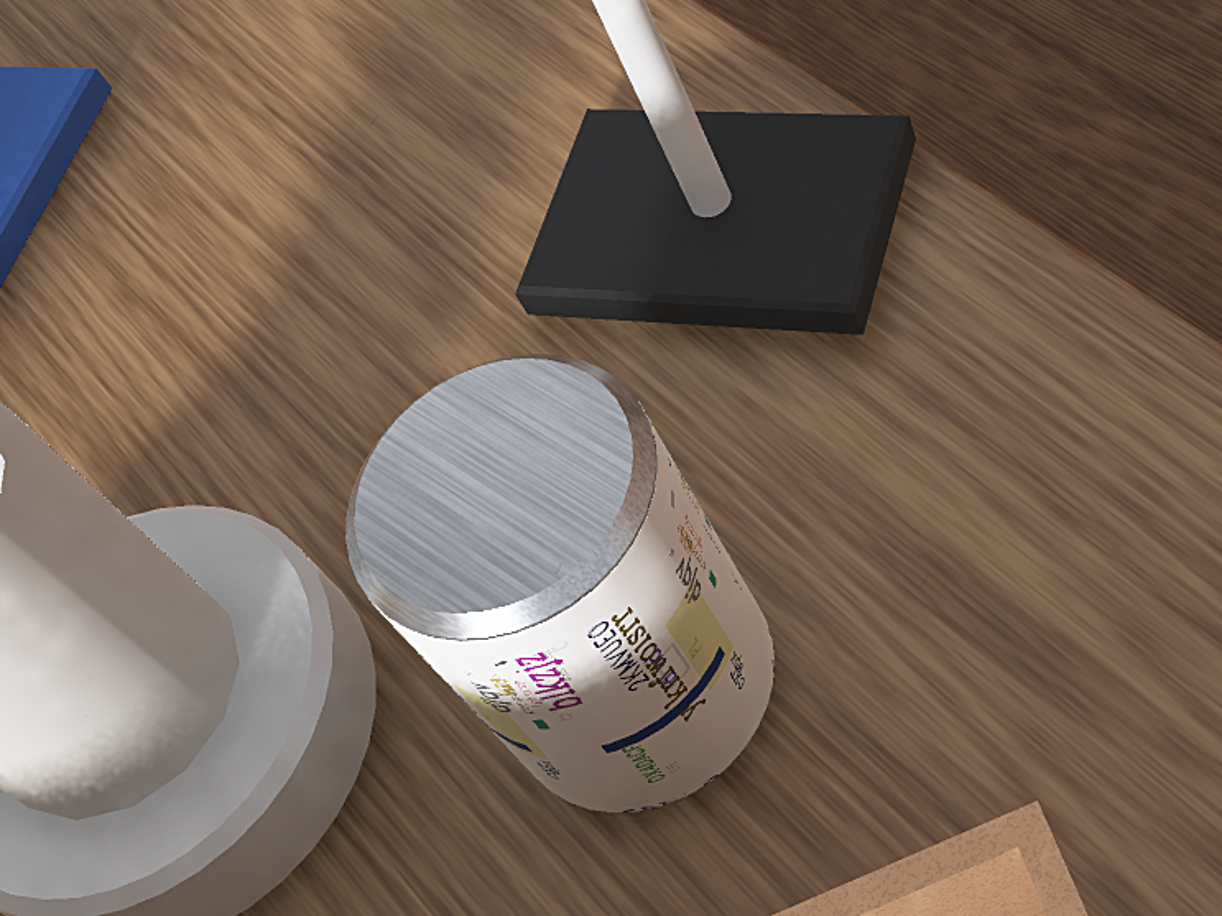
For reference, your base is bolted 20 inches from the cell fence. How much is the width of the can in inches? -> 2.8
